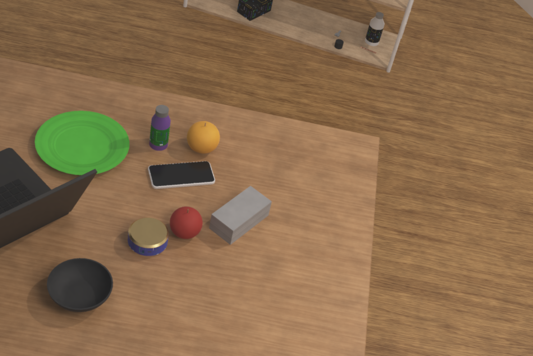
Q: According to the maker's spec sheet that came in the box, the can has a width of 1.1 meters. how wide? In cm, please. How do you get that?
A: 1.1 meters can't be right, so I'll go by the picture.
Depth ≈ 195.6 cm
Edges: (128, 236), (168, 236)
Apparent size = 168 - 128 = 40 px
Focal length ≈ 930 px
Actual size = depth * apparent size / focal length = 195.6 * 40 / 930 = 8.4 cm
